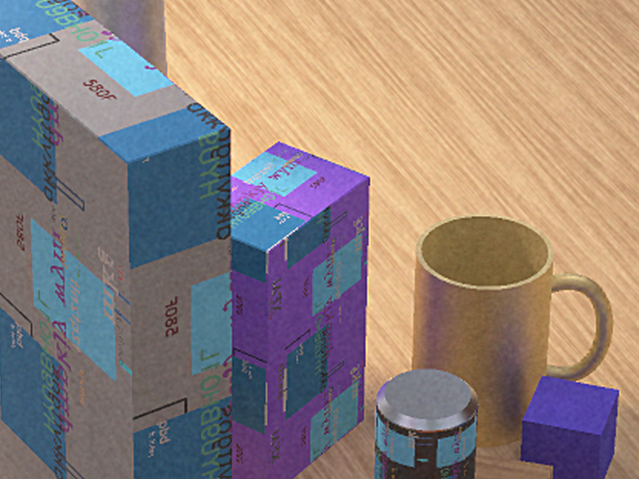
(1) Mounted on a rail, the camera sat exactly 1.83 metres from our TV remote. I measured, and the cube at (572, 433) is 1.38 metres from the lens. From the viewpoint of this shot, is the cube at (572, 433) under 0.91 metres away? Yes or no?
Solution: No.
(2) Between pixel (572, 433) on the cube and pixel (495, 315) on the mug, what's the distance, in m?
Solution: 0.06 metres.
